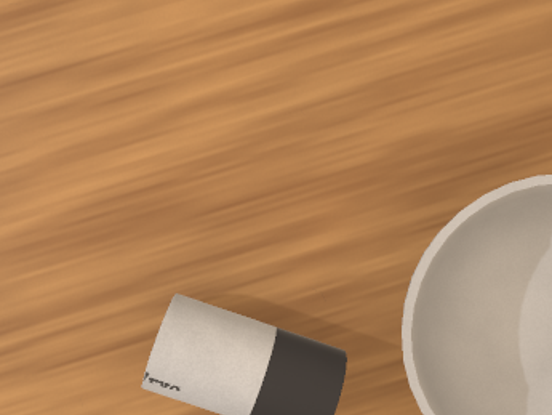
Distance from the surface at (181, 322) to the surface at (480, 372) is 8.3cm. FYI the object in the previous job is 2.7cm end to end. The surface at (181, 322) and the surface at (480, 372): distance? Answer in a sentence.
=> From the surface at (181, 322) to the surface at (480, 372) it is 8.3cm.
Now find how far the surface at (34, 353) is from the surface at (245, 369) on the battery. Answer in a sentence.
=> In the real scene, the surface at (245, 369) on the battery and the surface at (34, 353) are separated by 6.2cm, point to point.
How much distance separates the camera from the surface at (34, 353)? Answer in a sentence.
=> The z-distance from the camera to the surface at (34, 353) is 18.3cm.
